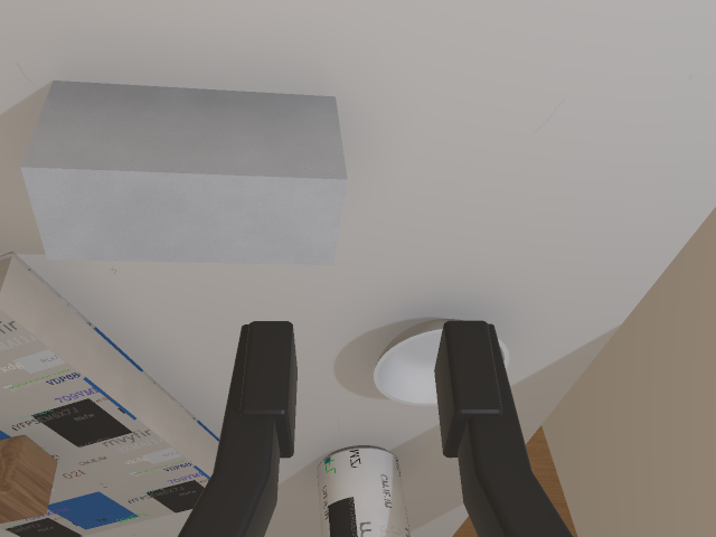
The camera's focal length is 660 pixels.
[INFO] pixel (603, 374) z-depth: 853mm
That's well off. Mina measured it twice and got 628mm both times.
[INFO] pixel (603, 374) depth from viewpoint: 628mm
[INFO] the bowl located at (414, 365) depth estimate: 319mm
